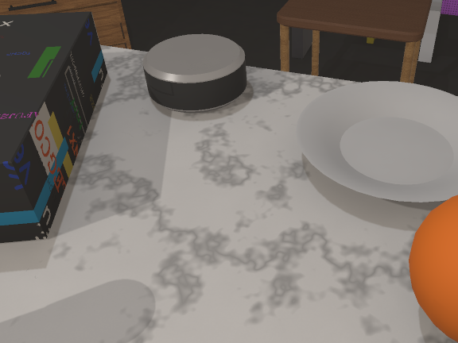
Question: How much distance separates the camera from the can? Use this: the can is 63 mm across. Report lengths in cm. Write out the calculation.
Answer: Actual span: about 6.3 cm (as stated)
Endpoints: (145, 76), (245, 70)
Apparent span = sqrt((245 - 145)^2 + (76 - 70)^2) = 100 px
Focal length: about 490 px
Distance = focal length * actual span / apparent span = 490 * 6.3 / 100 = 30.9 cm
